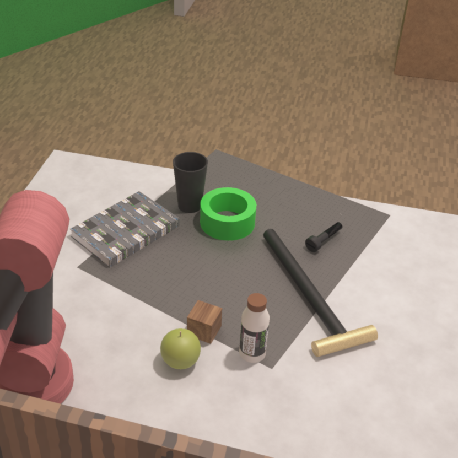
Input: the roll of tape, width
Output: Width-wise, the roll of tape comes in at 0.11 metres.
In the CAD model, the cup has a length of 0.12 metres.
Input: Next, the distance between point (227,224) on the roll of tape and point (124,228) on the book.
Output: Point (227,224) on the roll of tape and point (124,228) on the book are 0.2 metres apart.
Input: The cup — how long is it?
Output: Along its longest axis, the cup measures 0.12 metres.
